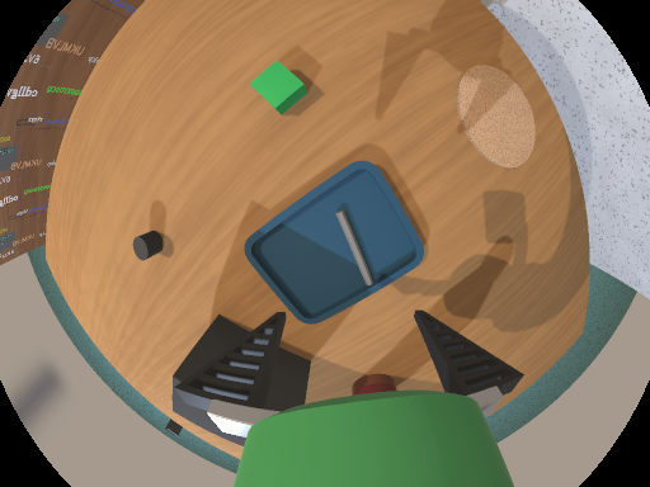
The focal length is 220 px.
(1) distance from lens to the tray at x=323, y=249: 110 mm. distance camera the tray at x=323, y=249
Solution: 110 mm
